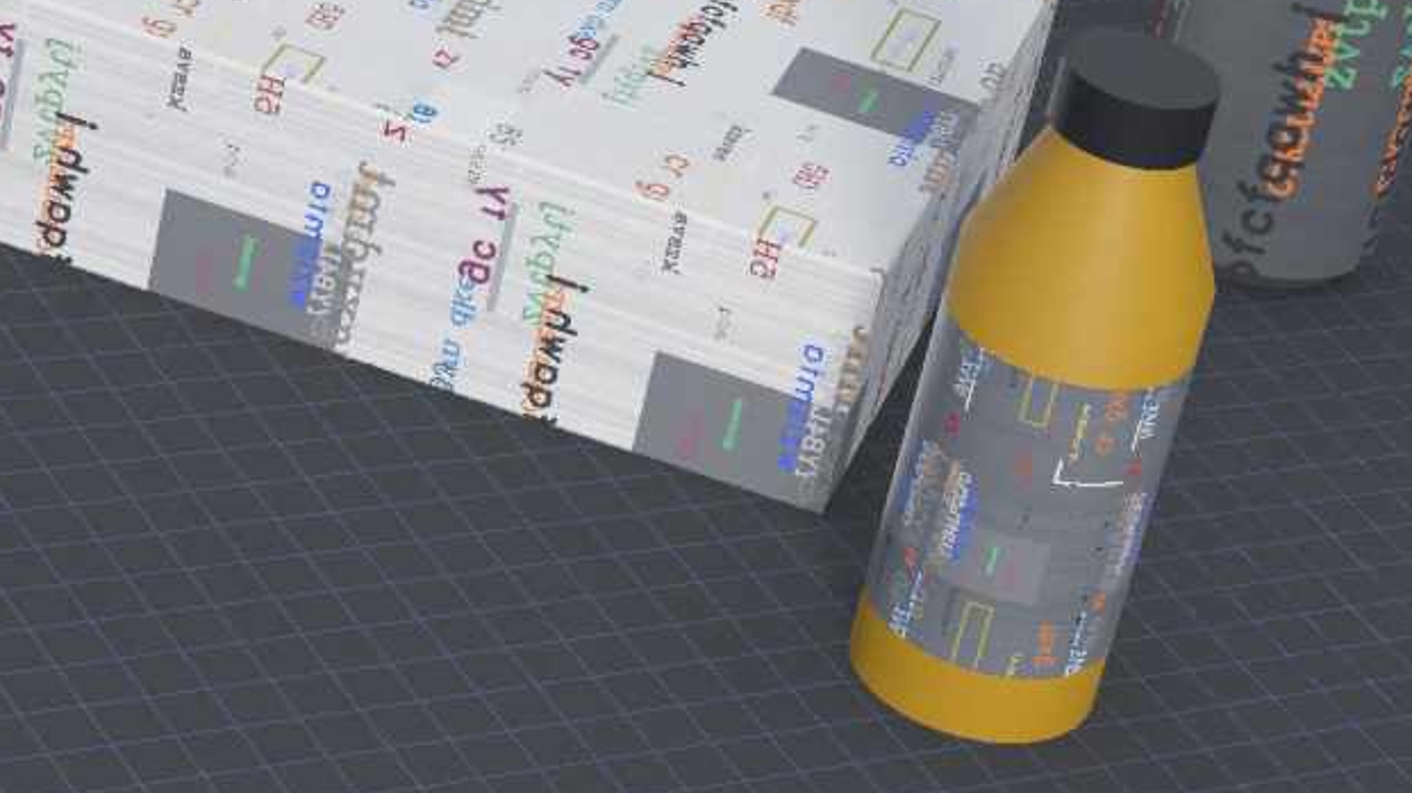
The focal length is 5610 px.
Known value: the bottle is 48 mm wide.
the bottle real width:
48 mm
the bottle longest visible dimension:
141 mm
